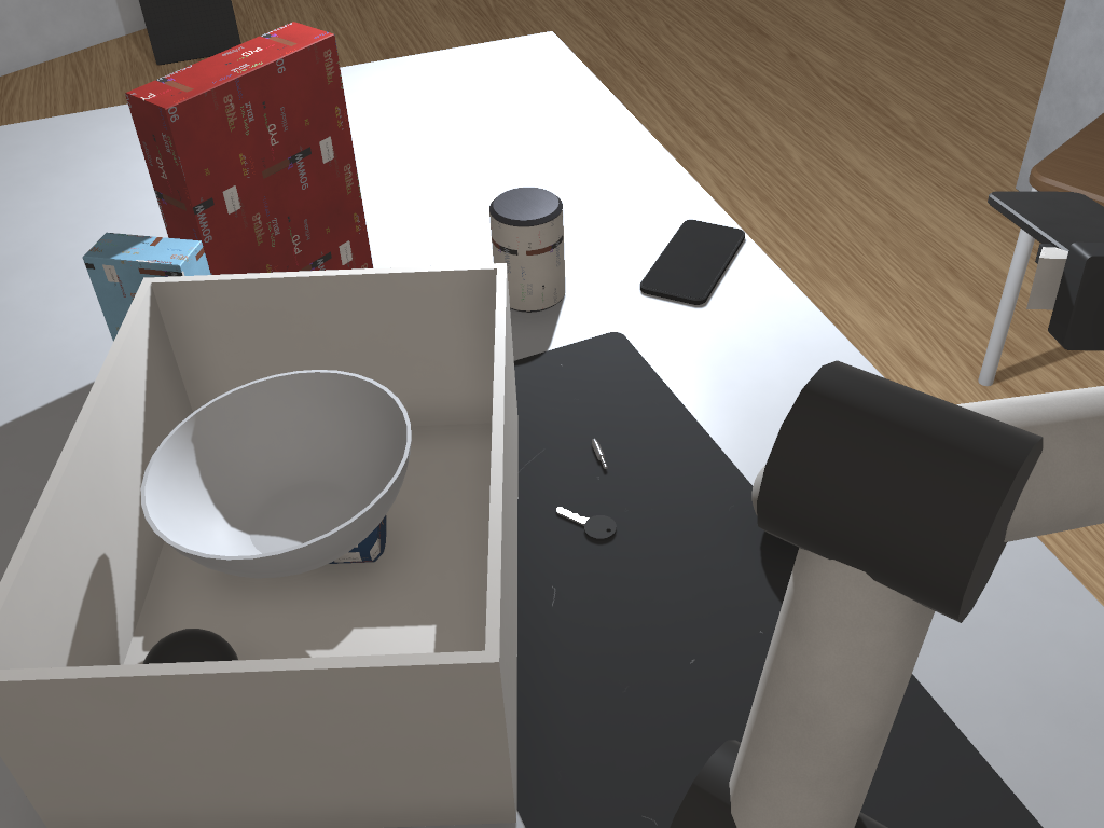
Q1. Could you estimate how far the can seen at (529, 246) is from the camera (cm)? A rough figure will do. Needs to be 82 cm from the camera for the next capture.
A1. 109

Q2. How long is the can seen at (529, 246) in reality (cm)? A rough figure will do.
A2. 13

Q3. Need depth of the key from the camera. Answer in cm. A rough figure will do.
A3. 90

